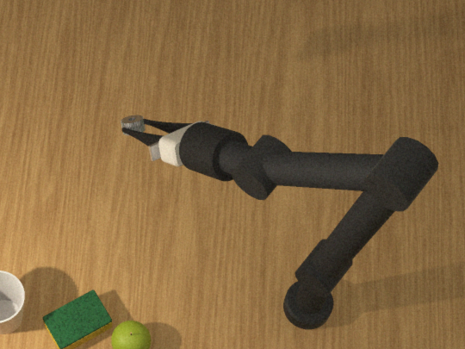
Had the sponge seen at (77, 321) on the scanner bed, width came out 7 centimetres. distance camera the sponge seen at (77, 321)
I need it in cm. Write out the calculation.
True span: about 7.0 cm (as stated)
Edges: (67, 303), (88, 340)
Span in the image = sqrt((88 - 67)^2 + (340 - 303)^2) = 43 px
Focal length: about 1090 px
Distance = focal length * true span / span in the image = 1090 * 7.0 / 43 = 177.4 cm
